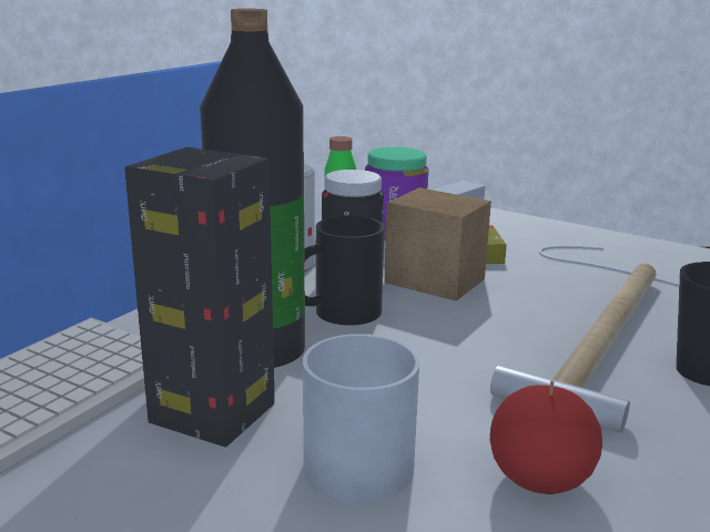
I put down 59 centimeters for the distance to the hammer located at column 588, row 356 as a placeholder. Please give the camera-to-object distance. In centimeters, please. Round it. 71
